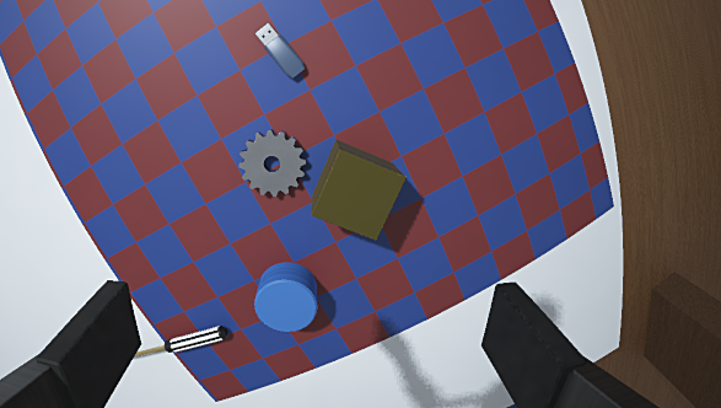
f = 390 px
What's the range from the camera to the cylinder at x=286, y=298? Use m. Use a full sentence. The cylinder at x=286, y=298 has a depth from the camera of 0.276 m.
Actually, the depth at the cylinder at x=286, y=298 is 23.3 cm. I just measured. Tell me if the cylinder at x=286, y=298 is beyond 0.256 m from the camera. No
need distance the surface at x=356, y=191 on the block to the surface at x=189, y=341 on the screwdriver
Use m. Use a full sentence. The surface at x=356, y=191 on the block and the surface at x=189, y=341 on the screwdriver are 0.171 m apart.
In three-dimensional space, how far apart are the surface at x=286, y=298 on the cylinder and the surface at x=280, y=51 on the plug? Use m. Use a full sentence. The straight-line distance between the surface at x=286, y=298 on the cylinder and the surface at x=280, y=51 on the plug is 0.148 m.
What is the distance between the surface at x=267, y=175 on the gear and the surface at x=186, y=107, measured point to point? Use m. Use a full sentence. A straight line from the surface at x=267, y=175 on the gear to the surface at x=186, y=107 would be 0.067 m long.
